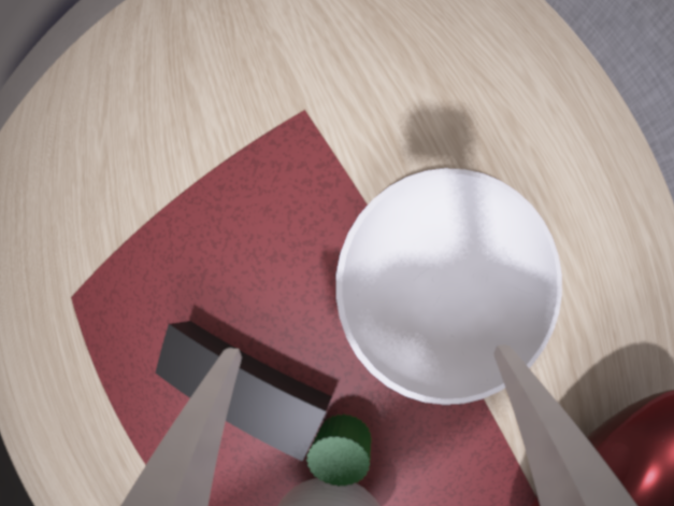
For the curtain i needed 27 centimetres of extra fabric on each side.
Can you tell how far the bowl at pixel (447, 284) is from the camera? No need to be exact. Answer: Roughly 17 centimetres.
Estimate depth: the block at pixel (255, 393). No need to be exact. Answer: The block at pixel (255, 393) sits about 15 centimetres away.
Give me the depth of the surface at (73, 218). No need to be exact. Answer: 22 centimetres from the camera.
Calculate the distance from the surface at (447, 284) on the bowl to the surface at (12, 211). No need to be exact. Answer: roughly 52 centimetres
